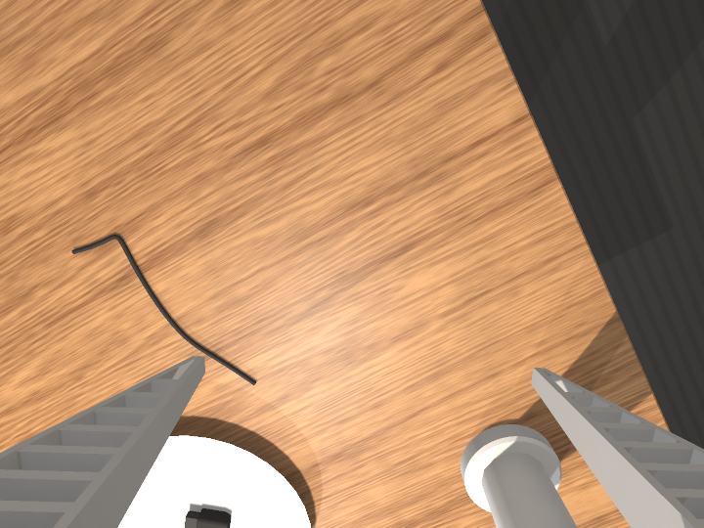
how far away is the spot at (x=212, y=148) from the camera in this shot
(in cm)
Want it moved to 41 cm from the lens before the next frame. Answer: approximately 34.1 cm
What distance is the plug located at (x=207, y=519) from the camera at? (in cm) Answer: approximately 42.1 cm
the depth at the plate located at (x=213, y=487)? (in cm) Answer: approximately 42.7 cm
